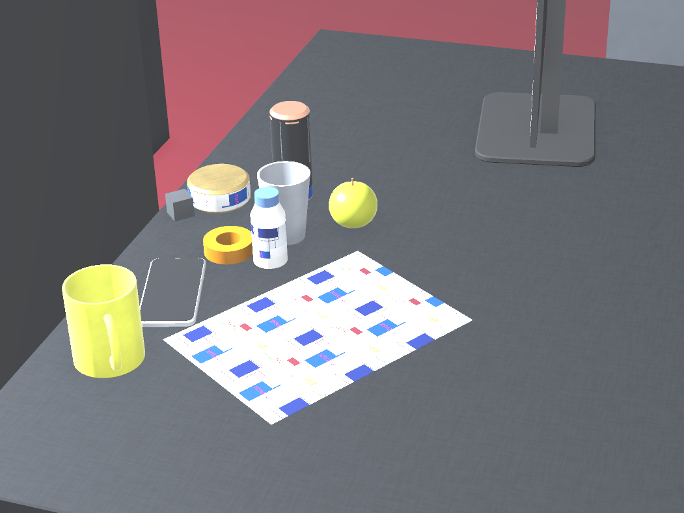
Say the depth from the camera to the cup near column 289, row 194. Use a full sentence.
The cup near column 289, row 194 is at a depth of 5.7 feet.
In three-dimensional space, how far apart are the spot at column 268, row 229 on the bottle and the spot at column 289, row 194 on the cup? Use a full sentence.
The spot at column 268, row 229 on the bottle and the spot at column 289, row 194 on the cup are 0.2 feet apart.
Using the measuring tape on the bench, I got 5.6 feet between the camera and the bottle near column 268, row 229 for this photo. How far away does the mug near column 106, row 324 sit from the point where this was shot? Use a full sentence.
Seen from the camera, the mug near column 106, row 324 lies at a depth of 4.9 feet.
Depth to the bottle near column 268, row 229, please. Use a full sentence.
The camera is separated from the bottle near column 268, row 229 by 5.6 feet.
